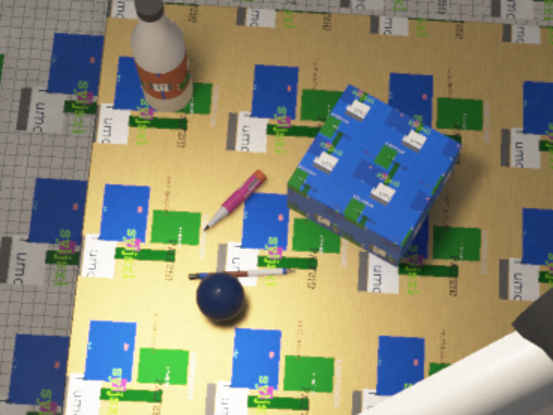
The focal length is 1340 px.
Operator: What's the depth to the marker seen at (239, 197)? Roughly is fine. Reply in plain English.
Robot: The marker seen at (239, 197) has a depth from the camera of 63 inches.
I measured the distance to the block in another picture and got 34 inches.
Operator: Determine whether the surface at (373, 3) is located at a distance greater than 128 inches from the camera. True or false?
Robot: false
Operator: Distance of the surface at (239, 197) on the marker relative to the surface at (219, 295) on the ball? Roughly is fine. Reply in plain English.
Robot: Straight-line distance, the surface at (219, 295) on the ball to the surface at (239, 197) on the marker: 5 inches.
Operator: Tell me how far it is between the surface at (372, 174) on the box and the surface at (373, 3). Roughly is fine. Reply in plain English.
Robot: Taking depth into account, the surface at (372, 174) on the box and the surface at (373, 3) are 38 inches apart.
